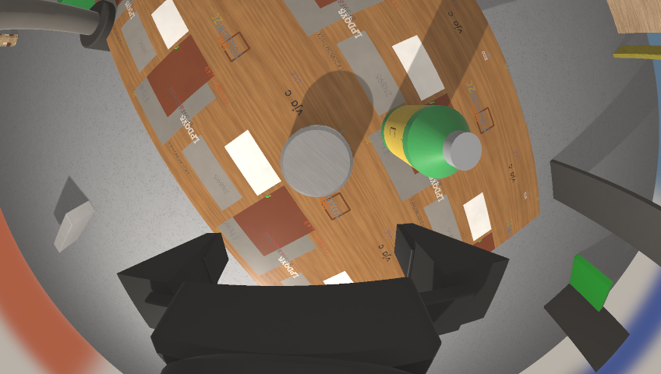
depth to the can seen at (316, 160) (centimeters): 27
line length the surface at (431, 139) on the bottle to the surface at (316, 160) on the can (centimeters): 13
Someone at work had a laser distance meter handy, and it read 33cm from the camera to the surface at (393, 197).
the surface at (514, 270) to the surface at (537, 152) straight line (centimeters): 85
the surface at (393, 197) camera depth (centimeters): 33
